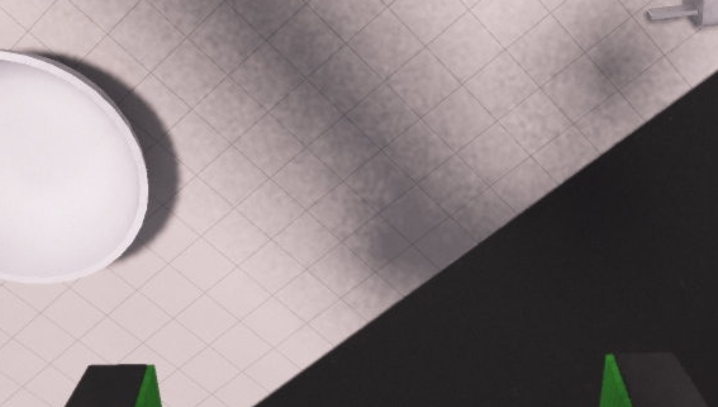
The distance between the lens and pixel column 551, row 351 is 56.2 in.
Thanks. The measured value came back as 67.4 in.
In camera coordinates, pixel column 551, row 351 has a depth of 67.4 in.
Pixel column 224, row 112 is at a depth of 16.5 in.
